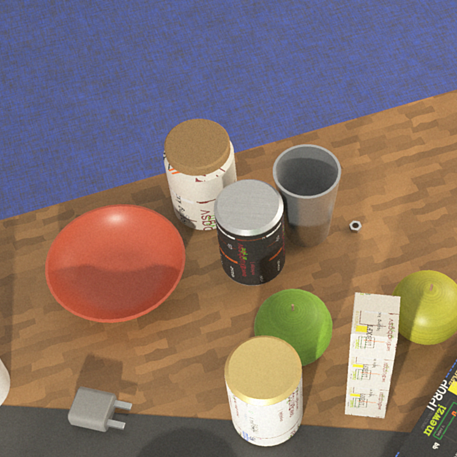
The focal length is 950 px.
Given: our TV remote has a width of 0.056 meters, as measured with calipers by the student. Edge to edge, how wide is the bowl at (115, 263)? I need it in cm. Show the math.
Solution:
Depth ≈ 106.3 cm
Edge pixels: (45, 263), (184, 263)
Apparent span = 184 - 45 = 139 px
Actual span = depth · apparent span / focal length = 106.3 · 139 / 950 = 15.6 cm
